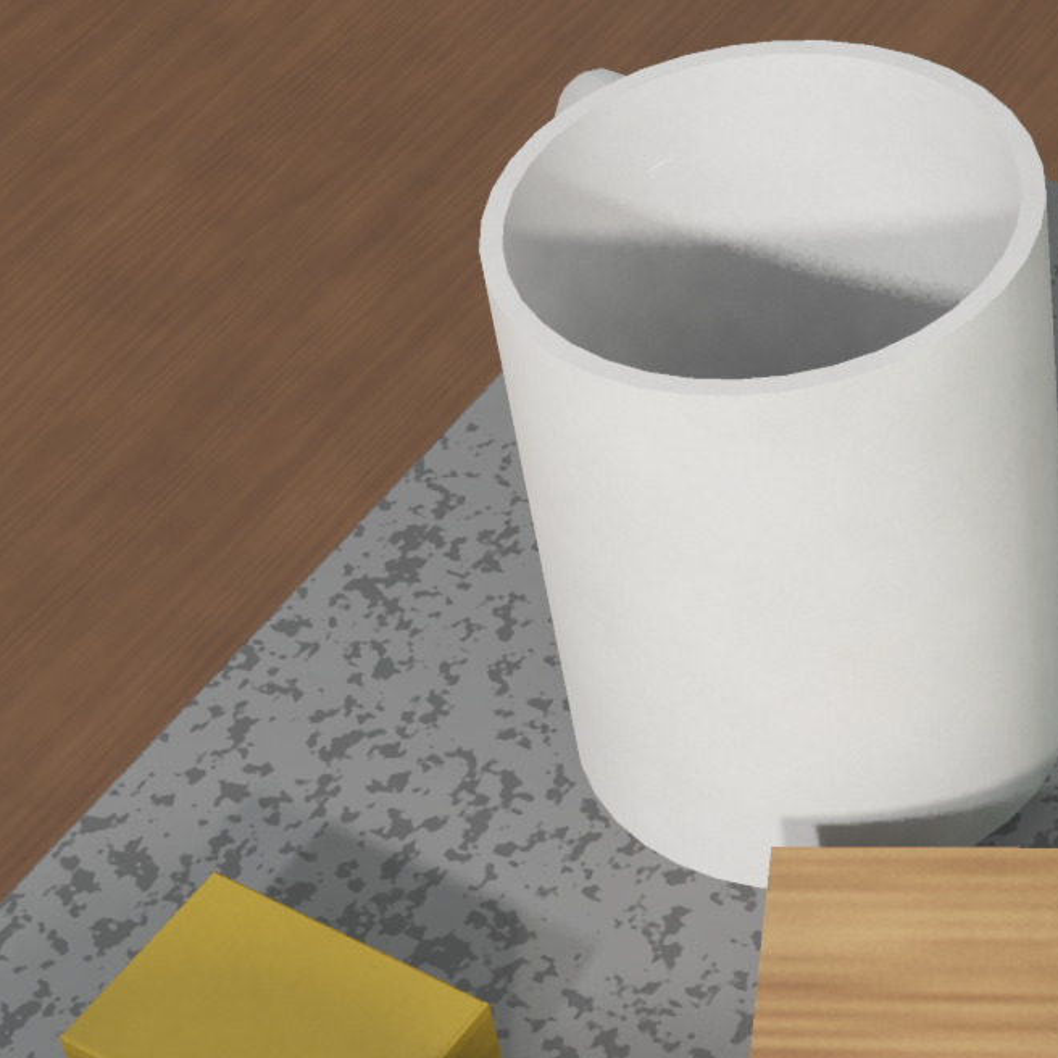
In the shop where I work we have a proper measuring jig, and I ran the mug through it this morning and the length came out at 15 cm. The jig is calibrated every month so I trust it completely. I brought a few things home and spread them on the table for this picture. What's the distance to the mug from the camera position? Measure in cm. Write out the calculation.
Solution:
True size ≈ 15.0 cm (as stated)
Endpoints: (729, 46), (886, 845)
Size in pixels = √((886 - 729)² + (845 - 46)²) = 814 px
Focal length ≈ 3430 px
Distance from the camera = focal length × true size / size in pixels = 3430 × 15.0 / 814 = 63.2 cm
